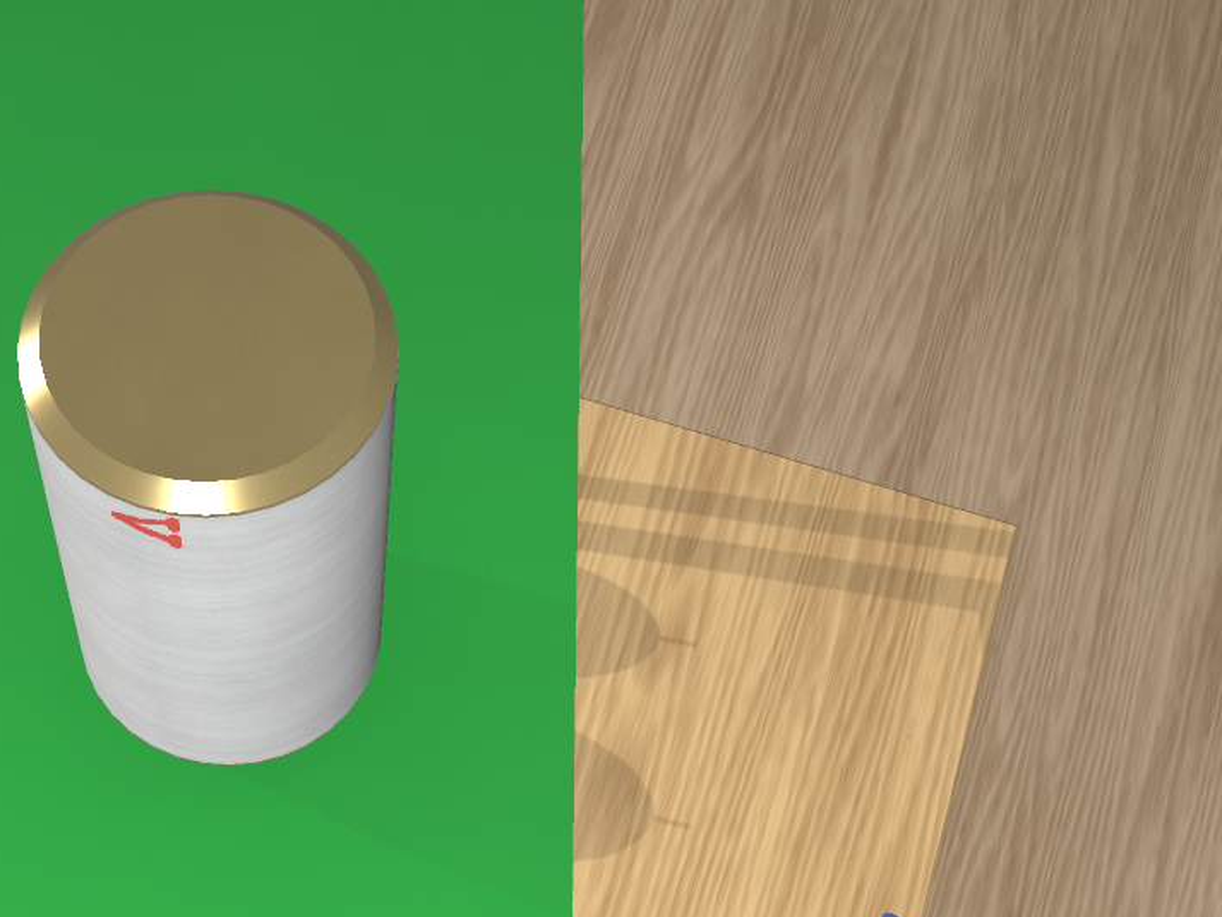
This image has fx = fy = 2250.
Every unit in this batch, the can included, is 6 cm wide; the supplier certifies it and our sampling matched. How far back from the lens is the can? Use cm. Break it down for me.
Actual size: about 6.0 cm, as given
Opposite edges: (50, 515), (393, 437)
Apparent size = sqrt((393 - 50)^2 + (515 - 437)^2) = 352 px
Depth = focal length * actual size / apparent size = 2250 * 6.0 / 352 = 38.4 cm
